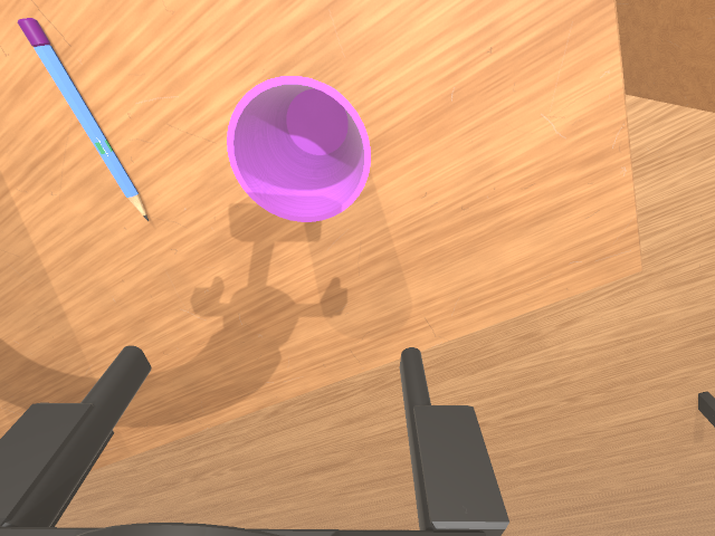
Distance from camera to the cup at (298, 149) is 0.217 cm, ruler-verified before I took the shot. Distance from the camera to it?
That 0.217 cm doesn't fit this picture. I'd estimate 0.217 meters.

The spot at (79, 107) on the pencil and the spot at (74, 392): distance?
Approximately 0.363 meters.

